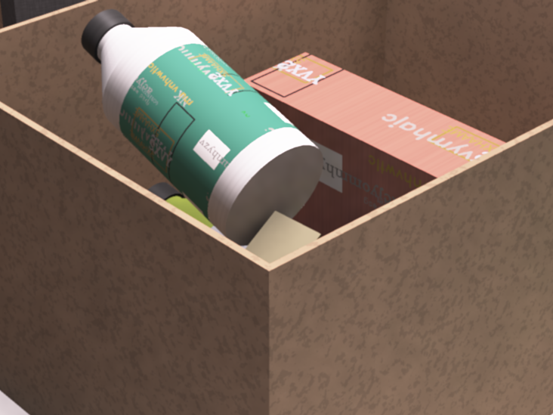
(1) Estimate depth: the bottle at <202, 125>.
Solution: Around 72.1 cm
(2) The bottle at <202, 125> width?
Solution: Around 6.8 cm
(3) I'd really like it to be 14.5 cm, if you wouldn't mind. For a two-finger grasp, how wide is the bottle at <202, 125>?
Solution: Around 6.8 cm
